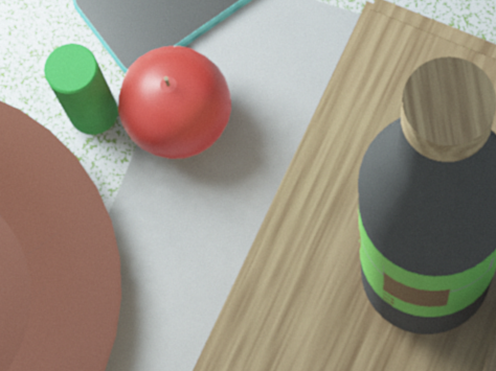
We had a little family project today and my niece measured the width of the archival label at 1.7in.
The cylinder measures 1.2in across.
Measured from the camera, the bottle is 21.2in away.
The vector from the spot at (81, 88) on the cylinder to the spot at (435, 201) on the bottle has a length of 14.8in.
